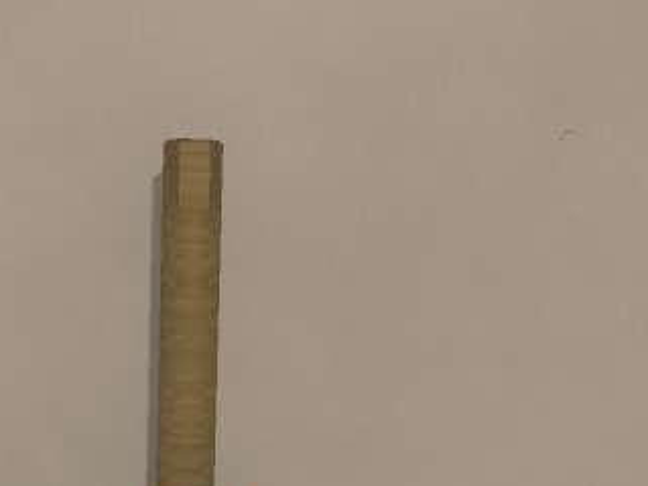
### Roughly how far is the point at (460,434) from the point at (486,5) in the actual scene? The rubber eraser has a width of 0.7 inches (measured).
2.7 inches or so.

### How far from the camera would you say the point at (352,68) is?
9 inches, roughly.

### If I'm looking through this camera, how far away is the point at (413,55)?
It's 9 inches away.

